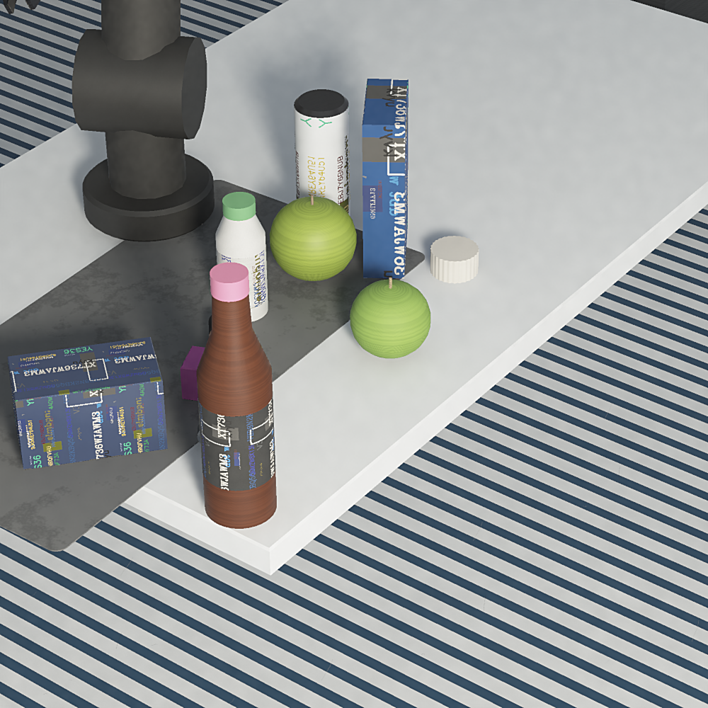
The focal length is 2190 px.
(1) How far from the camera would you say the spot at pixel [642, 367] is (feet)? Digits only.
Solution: 10
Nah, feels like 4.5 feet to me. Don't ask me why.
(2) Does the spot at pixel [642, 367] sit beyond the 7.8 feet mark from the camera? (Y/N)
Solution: Y
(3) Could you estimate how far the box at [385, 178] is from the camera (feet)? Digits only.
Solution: 6.7
